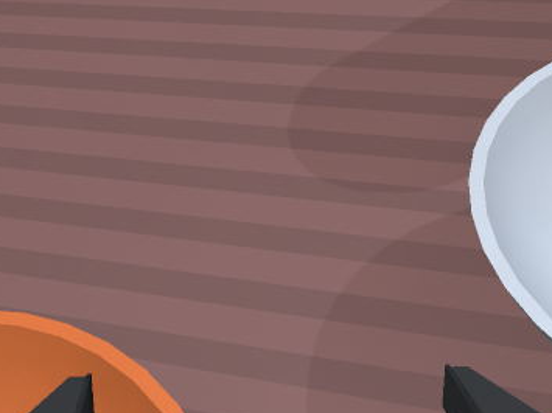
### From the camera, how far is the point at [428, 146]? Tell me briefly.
The distance from the camera to the point at [428, 146] is 22.3 cm.

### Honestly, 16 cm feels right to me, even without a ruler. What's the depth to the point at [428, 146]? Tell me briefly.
Seen from the camera, the point at [428, 146] lies at a depth of 22.3 cm.

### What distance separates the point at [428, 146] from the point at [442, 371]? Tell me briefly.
The 3D distance between the point at [428, 146] and the point at [442, 371] comes to 7 cm.

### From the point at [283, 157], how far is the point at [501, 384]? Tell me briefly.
From the point at [283, 157] to the point at [501, 384] it is 8.6 cm.

